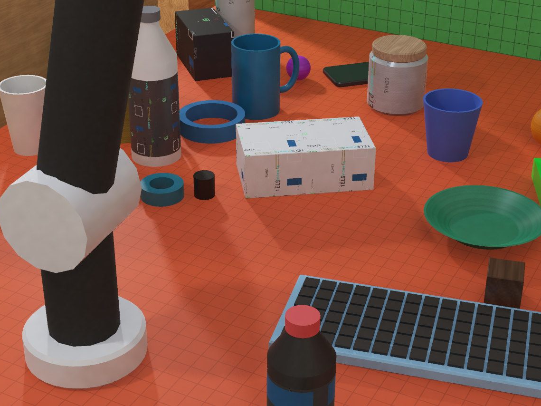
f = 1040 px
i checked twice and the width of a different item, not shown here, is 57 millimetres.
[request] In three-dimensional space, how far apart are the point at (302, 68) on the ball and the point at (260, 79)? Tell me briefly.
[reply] About 158 millimetres apart.
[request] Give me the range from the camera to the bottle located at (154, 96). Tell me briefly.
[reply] Somewhere near 1368 millimetres.
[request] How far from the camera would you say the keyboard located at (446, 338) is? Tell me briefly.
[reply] About 1058 millimetres.
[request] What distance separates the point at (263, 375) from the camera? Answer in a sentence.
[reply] Its depth is about 1032 millimetres.
